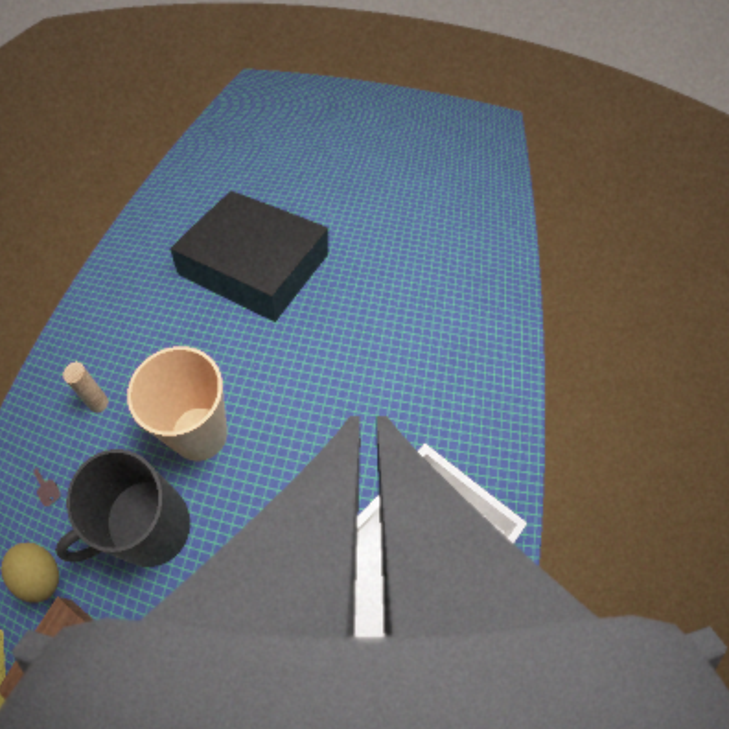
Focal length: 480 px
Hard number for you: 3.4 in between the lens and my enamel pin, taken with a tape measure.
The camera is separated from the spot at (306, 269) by 21.4 in.
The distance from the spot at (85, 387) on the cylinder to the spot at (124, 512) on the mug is 5 in.
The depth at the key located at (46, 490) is 15.7 in.
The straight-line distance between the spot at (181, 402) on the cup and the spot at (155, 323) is 5 in.
